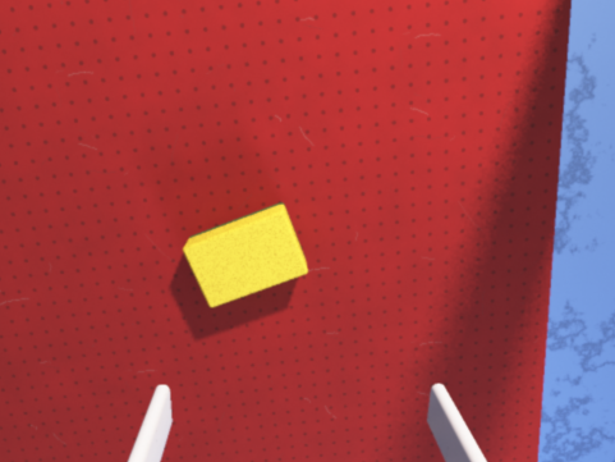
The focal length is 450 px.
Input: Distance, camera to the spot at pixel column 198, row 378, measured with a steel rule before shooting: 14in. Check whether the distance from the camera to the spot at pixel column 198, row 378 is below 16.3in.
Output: yes
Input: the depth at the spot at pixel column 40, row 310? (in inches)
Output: 12.9in
